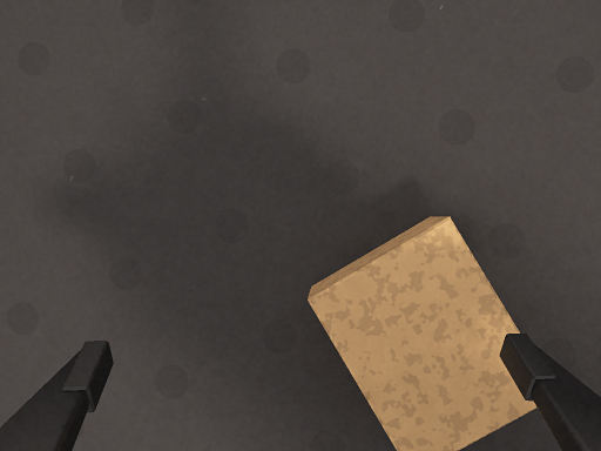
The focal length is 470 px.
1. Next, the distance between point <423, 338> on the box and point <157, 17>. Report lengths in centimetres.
15.5 centimetres.
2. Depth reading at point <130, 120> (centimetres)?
18.5 centimetres.
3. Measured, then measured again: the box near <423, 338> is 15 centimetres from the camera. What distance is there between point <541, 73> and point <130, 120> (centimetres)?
16.2 centimetres.
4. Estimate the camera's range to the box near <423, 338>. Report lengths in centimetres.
15 centimetres.
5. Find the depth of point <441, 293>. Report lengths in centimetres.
14.9 centimetres.
